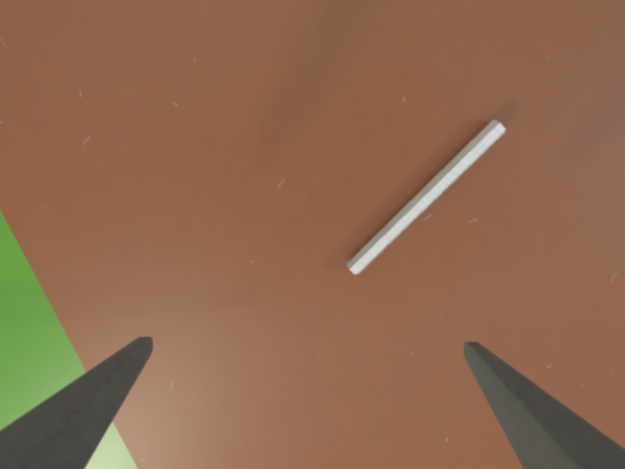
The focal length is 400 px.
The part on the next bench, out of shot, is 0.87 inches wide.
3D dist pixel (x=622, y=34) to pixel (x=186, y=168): 6 inches.
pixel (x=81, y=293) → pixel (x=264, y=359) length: 3 inches.
